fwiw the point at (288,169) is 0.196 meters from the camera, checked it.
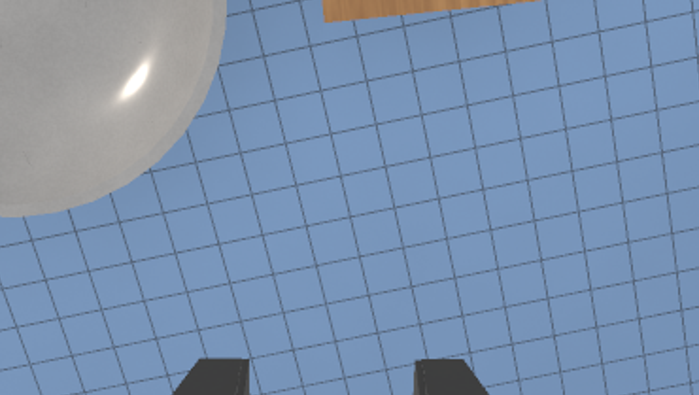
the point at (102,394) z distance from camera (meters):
0.216
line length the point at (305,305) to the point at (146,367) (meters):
0.037
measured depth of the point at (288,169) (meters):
0.196
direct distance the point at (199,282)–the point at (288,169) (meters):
0.031
